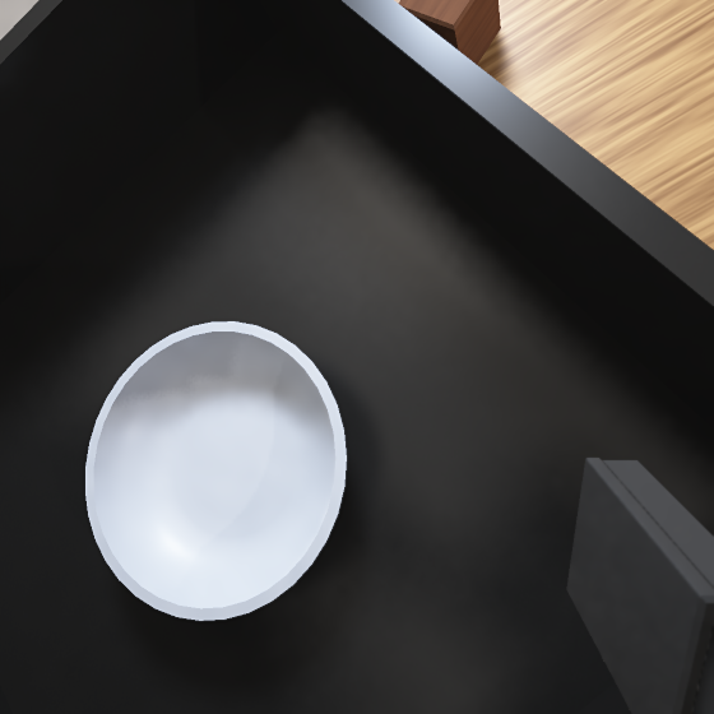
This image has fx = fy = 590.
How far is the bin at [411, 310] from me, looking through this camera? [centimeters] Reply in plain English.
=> The camera sees the bin at [411, 310] at a depth of 17.8 centimetres.
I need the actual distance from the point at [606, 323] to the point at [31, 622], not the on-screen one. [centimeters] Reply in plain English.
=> The direct distance between the point at [606, 323] and the point at [31, 622] works out to 20.1 centimetres.
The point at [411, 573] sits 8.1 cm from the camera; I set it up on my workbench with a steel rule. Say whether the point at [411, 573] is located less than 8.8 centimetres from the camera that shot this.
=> yes
